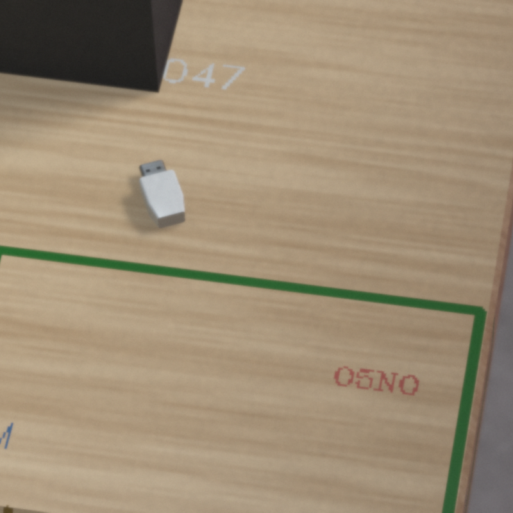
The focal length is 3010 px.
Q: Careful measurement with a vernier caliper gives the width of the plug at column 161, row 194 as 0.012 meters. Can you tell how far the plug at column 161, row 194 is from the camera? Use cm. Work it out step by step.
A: Real size = 1.2 cm, as given
Opposite edges: (143, 200), (180, 186)
Size in pixels = sqrt((180 - 143)^2 + (200 - 186)^2) = 40 px
Depth = focal length * real size / size in pixels = 3010 * 1.2 / 40 = 90.3 cm
